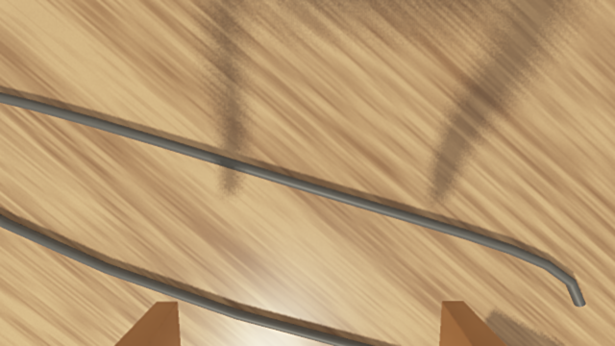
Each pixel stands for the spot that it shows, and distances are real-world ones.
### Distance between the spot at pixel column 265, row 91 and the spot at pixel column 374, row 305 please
9.9 cm

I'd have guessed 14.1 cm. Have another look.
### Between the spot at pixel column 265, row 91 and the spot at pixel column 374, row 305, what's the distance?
9.9 cm

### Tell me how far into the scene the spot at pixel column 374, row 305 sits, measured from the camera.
15.1 cm

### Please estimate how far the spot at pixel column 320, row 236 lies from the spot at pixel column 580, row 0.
13.2 cm

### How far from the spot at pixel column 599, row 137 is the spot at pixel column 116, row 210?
19.6 cm

